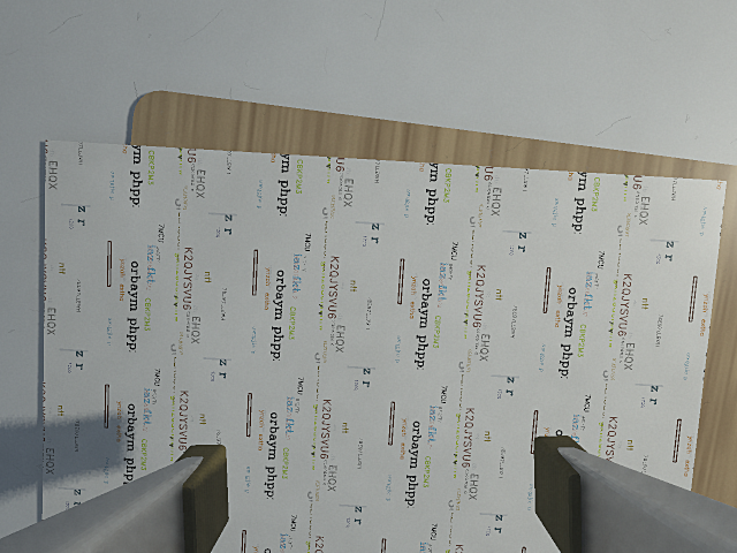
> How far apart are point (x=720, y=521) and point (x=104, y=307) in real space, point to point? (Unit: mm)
I get 228 mm.
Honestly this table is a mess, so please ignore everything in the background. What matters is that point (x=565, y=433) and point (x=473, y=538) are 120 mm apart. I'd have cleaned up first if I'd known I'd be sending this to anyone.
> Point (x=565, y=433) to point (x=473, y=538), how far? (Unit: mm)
Straight line: 120 mm.
